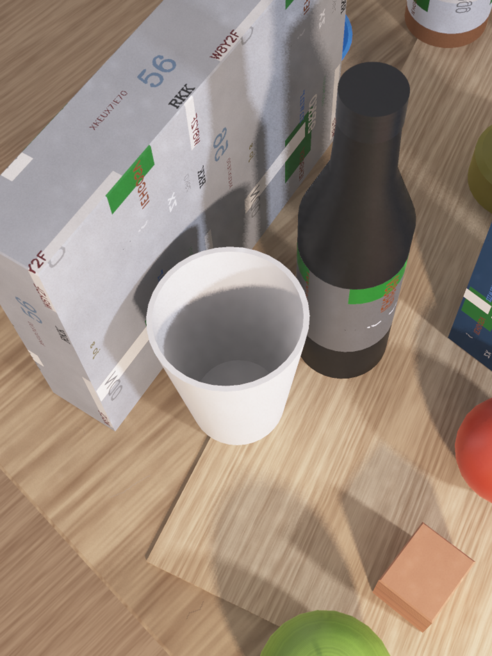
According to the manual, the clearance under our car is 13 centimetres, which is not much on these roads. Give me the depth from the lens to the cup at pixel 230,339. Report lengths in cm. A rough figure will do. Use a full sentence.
Along the camera's viewing axis, the cup at pixel 230,339 is 54 centimetres out.
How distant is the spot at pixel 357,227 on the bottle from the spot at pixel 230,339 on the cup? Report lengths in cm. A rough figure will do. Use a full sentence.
The Euclidean distance from the spot at pixel 230,339 on the cup to the spot at pixel 357,227 on the bottle measures 15 centimetres.
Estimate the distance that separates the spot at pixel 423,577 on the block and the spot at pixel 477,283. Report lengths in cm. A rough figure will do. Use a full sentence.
A string stretched from the spot at pixel 423,577 on the block to the spot at pixel 477,283 would measure 16 centimetres.
